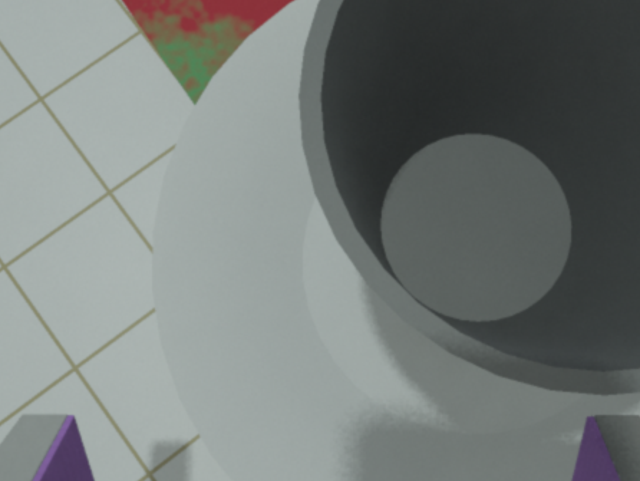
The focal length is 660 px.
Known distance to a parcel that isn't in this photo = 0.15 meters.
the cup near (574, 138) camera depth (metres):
0.154
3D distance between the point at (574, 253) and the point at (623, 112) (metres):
0.04
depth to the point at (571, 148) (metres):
0.157
